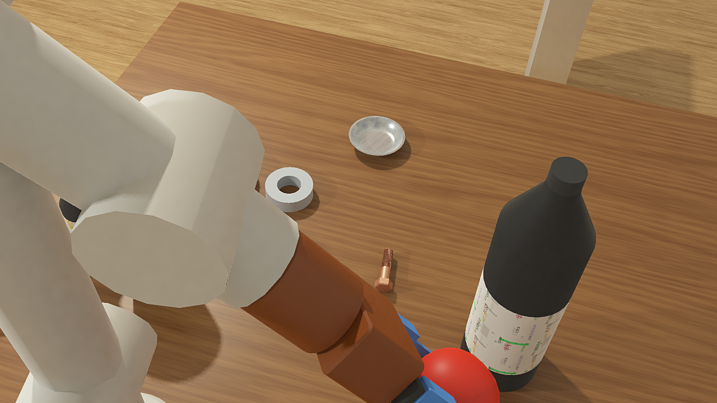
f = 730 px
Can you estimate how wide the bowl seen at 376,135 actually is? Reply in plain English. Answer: About 0.079 m.
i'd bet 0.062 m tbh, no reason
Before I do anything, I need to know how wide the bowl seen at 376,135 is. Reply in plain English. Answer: That'd be about 0.079 m.
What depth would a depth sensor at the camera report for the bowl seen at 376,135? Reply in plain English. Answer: Estimated at 1.054 m.
